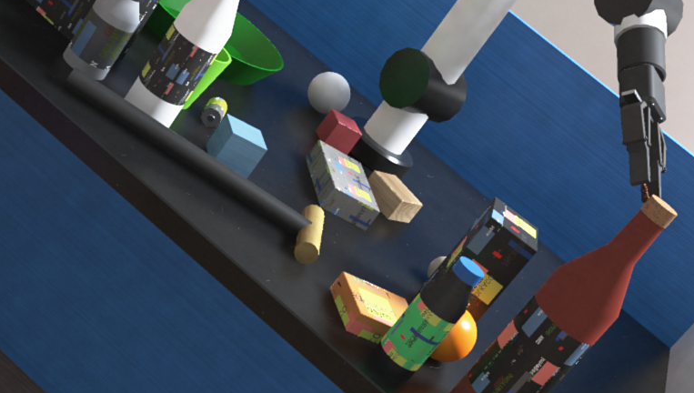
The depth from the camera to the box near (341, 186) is 135 centimetres.
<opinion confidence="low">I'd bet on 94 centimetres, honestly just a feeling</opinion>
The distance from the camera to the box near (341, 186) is 135 centimetres.
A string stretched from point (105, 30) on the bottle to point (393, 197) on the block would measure 46 centimetres.
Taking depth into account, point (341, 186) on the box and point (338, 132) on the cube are 21 centimetres apart.
